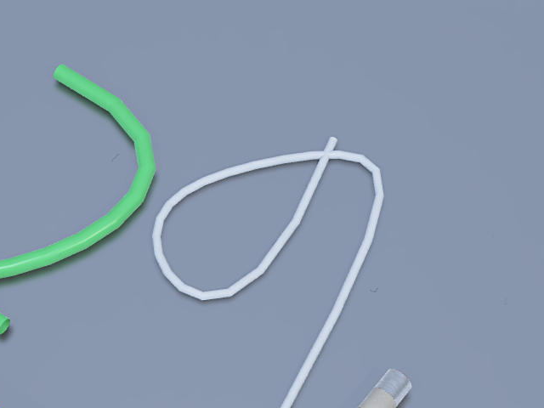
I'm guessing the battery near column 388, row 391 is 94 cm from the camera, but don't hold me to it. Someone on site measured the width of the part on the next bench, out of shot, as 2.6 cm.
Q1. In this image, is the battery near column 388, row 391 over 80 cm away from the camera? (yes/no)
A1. No

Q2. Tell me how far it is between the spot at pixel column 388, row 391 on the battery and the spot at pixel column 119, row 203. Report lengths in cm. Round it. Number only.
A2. 13

